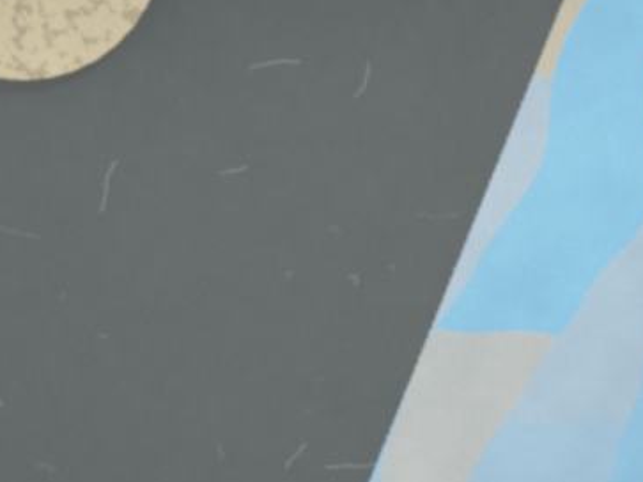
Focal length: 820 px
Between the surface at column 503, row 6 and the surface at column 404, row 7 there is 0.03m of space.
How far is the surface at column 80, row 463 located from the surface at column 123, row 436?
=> roughly 0.02m
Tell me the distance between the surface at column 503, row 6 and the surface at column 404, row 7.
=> 0.03m
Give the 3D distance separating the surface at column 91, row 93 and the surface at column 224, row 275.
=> roughly 0.07m
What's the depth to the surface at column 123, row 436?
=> roughly 0.28m
